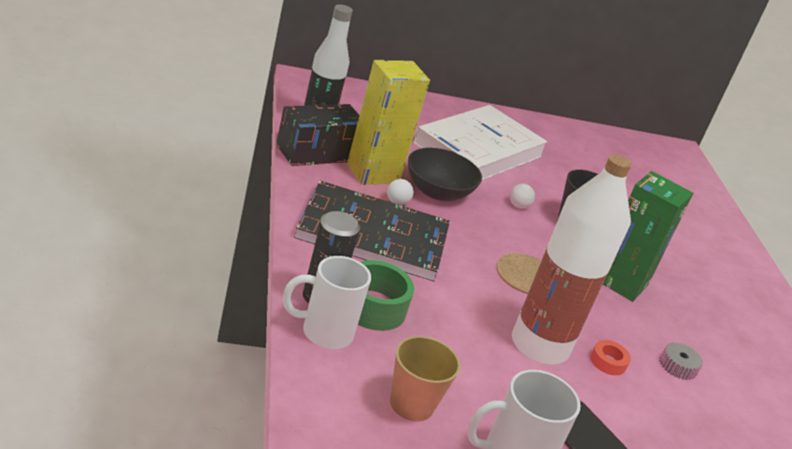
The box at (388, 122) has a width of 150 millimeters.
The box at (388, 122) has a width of 150 millimeters.
